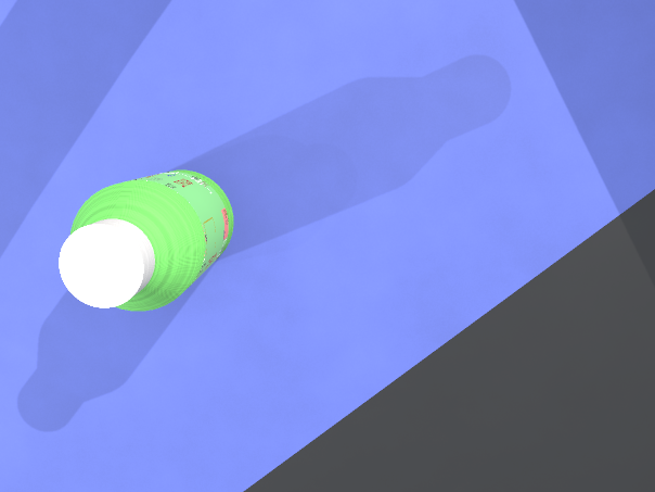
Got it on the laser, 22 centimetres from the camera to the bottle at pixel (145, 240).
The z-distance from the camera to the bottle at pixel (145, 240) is 22 centimetres.
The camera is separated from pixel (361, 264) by 32.2 centimetres.
